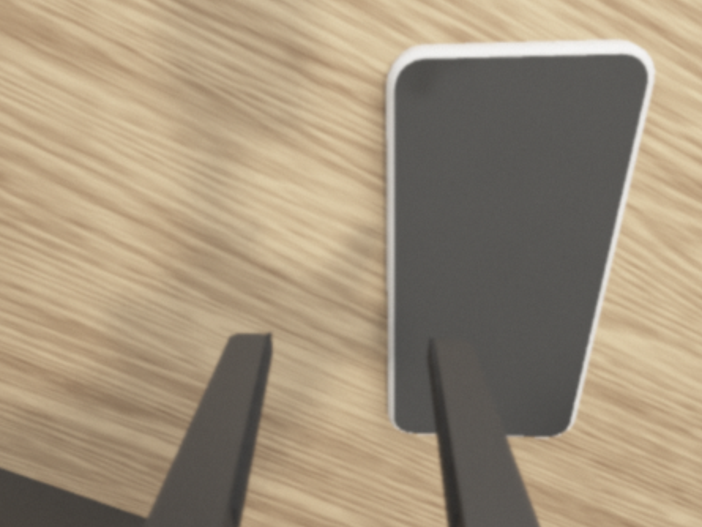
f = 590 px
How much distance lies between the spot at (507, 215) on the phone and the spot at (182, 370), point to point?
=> It's about 14 cm.
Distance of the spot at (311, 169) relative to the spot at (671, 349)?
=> It comes to 14.5 cm.
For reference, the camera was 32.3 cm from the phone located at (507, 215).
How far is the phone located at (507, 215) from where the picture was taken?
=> It's 32.3 cm away.
